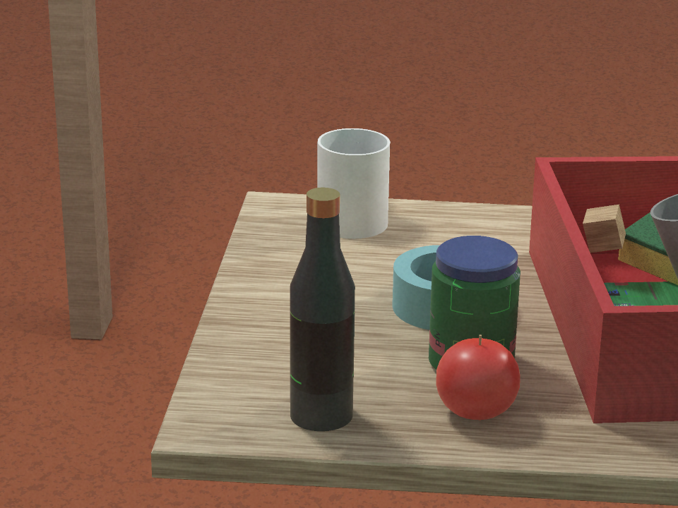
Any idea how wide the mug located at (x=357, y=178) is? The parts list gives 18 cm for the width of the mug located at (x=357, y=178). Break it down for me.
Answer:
True span = 18.0 cm (given)
No estimate is needed, so the answer is 18.0 cm.
